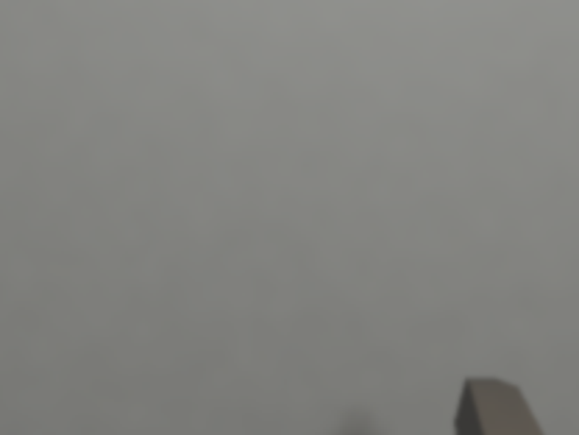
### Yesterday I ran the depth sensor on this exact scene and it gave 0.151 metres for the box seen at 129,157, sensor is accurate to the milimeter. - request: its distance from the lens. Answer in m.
0.151

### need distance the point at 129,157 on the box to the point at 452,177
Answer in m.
0.042

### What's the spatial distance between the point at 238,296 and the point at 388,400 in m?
0.025

